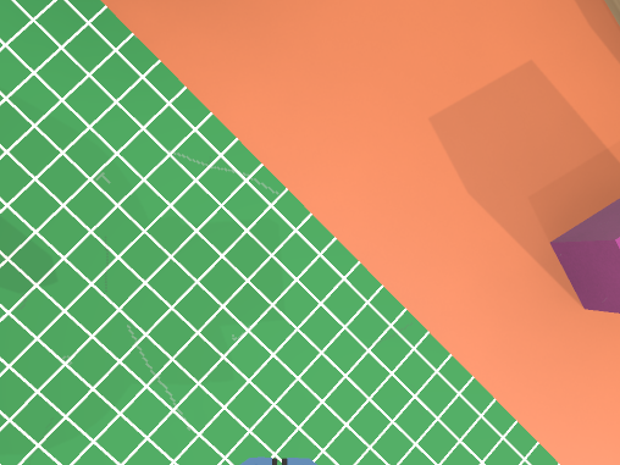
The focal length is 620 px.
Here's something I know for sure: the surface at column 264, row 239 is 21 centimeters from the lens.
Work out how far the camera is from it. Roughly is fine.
21 centimeters.
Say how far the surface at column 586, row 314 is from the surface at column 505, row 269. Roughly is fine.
4 centimeters.
